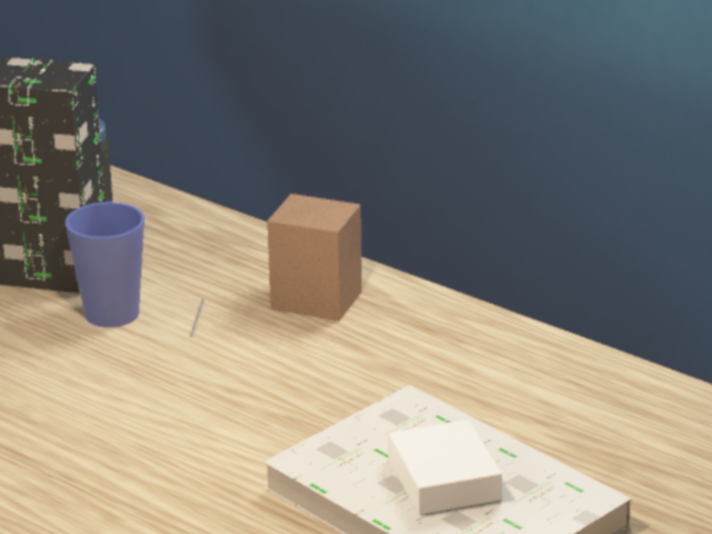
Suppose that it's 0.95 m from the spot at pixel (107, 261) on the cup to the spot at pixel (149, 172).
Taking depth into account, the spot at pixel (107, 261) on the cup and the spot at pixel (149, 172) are 0.95 m apart.
